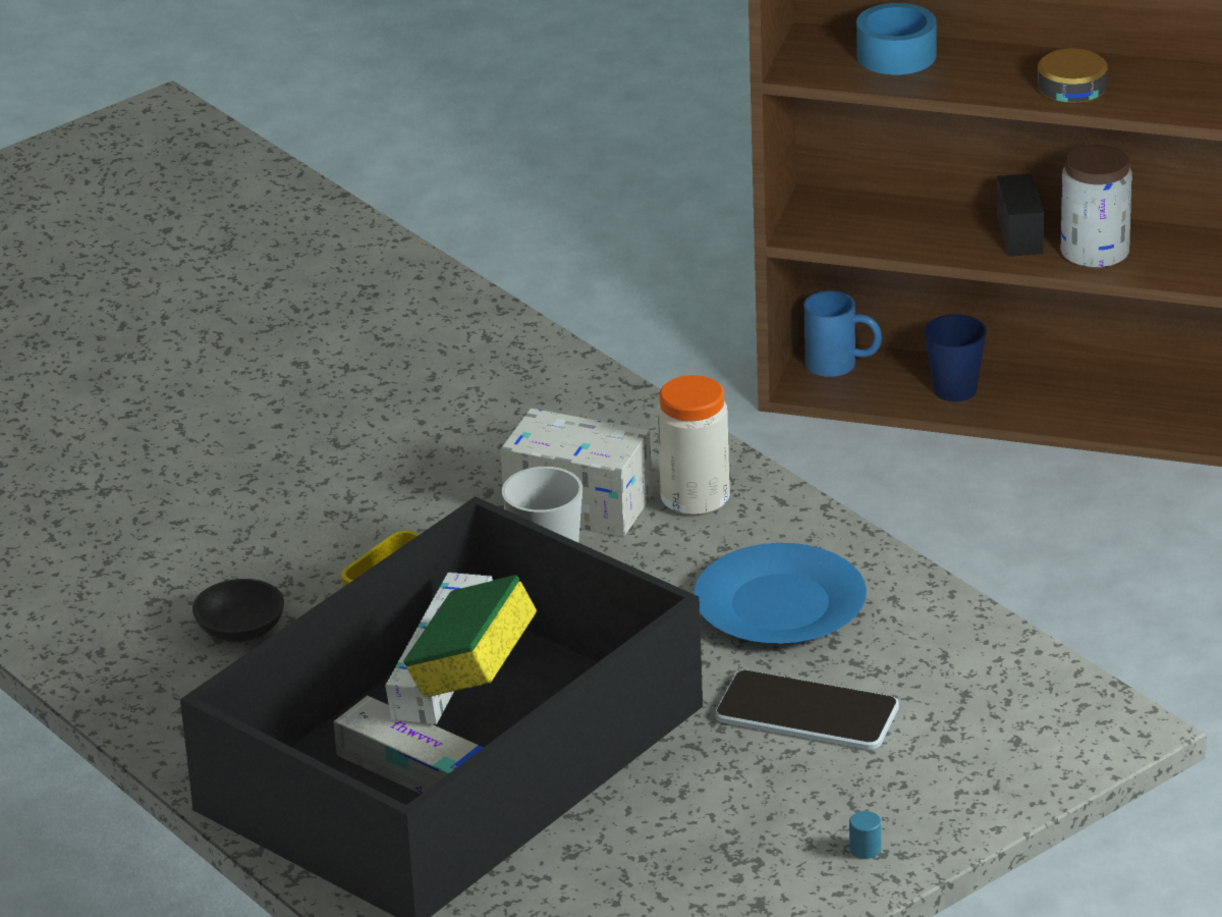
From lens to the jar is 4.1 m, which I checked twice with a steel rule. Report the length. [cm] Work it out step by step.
Depth = 410.0 cm (your figure)
Edges: (690, 375), (696, 514)
Size in pixels = sqrt((696 - 690)^2 + (514 - 375)^2) = 139 px
Focal length ≈ 4330 px
Physical size = depth * size in pixels / focal length = 410.0 * 139 / 4330 = 13.2 cm
